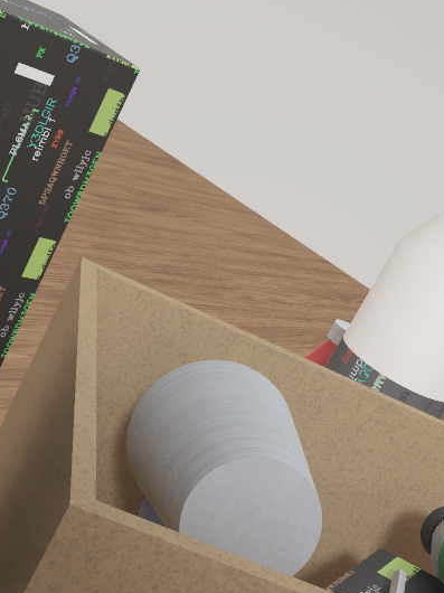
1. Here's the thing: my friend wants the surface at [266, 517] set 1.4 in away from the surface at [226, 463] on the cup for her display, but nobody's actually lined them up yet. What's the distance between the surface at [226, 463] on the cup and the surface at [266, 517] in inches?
approx. 1.2 in
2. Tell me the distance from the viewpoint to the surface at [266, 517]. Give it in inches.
approx. 17.6 in
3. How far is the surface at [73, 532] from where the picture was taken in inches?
approx. 13.3 in
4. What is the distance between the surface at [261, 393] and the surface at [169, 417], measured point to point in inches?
approx. 1.8 in
